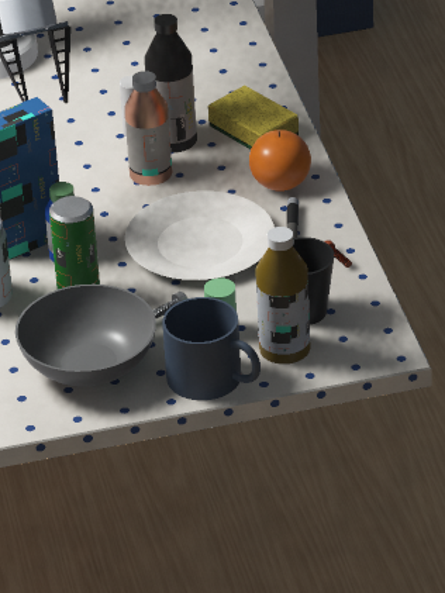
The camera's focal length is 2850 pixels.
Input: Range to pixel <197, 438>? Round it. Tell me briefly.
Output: About 14 ft.
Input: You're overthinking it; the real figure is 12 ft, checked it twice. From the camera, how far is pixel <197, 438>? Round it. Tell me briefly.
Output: Depth: 12 ft.
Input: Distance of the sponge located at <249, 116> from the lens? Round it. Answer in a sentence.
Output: That's 10 ft.
